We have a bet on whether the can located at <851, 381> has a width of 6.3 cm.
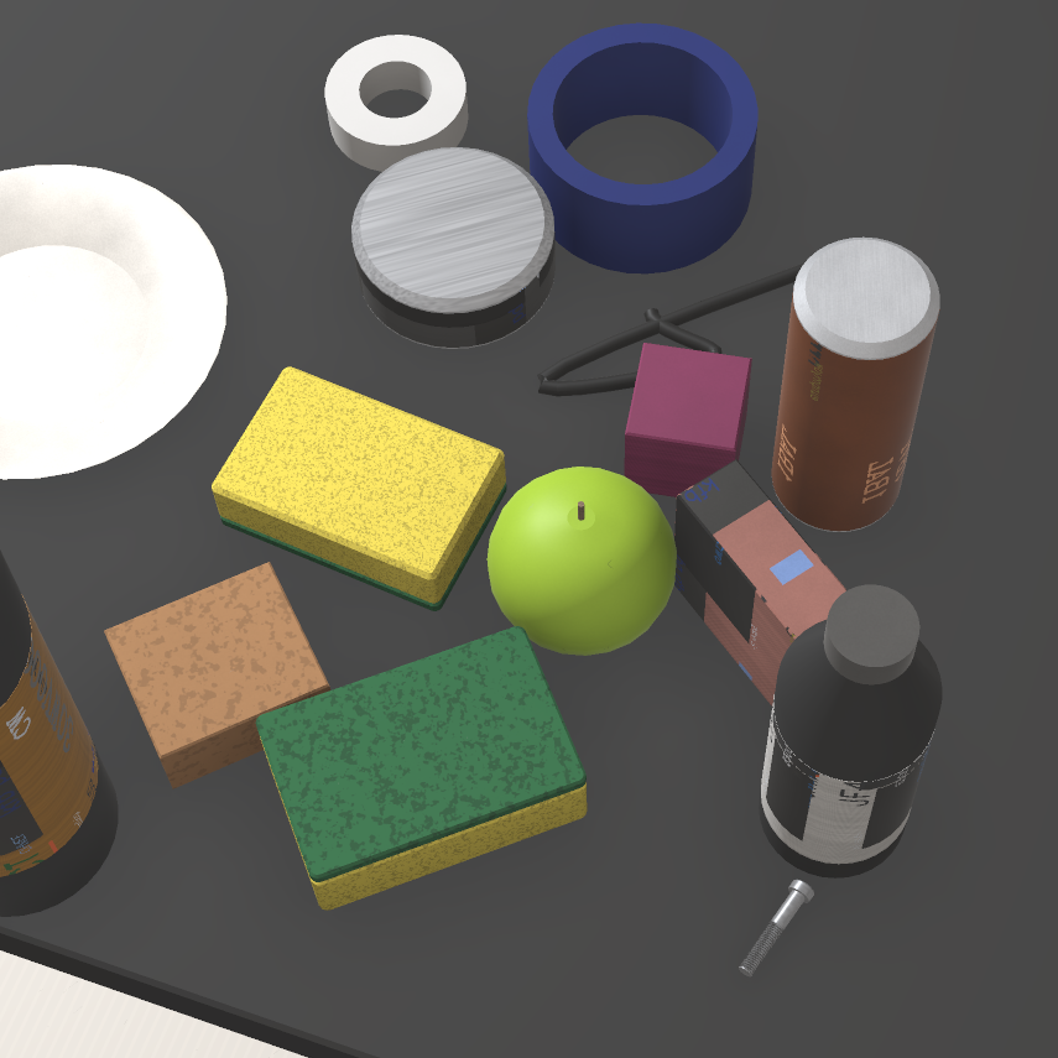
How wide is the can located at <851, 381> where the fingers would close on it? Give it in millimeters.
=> 51 mm
